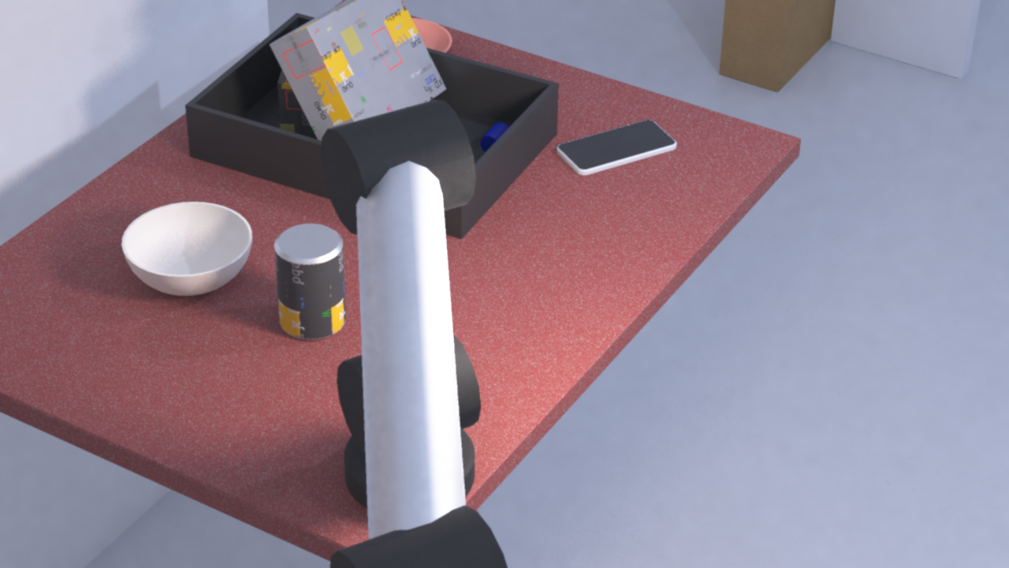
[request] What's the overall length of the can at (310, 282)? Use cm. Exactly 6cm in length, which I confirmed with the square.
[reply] 6cm
